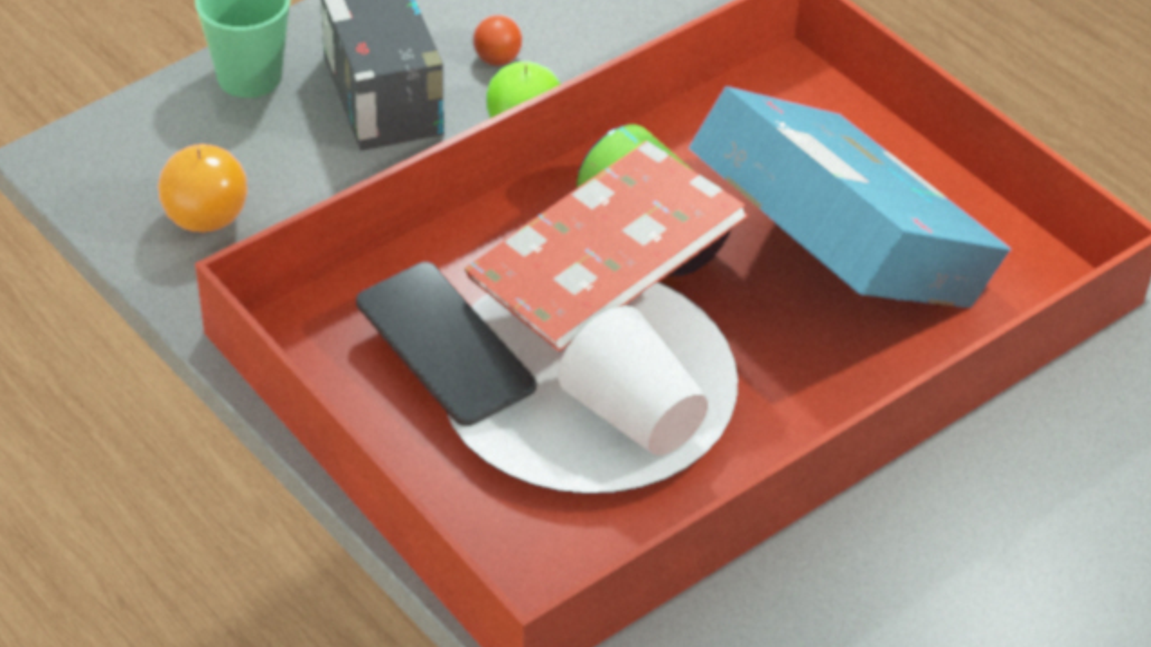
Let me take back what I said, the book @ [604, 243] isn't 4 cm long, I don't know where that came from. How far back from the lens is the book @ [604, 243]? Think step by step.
Real size ≈ 17.9 cm
Opposite edges: (509, 311), (699, 175)
Size in pixels = sqrt((699 - 509)^2 + (311 - 175)^2) = 234 px
Focal length ≈ 2240 px
Depth = focal length * real size / size in pixels = 2240 * 17.9 / 234 = 171.4 cm
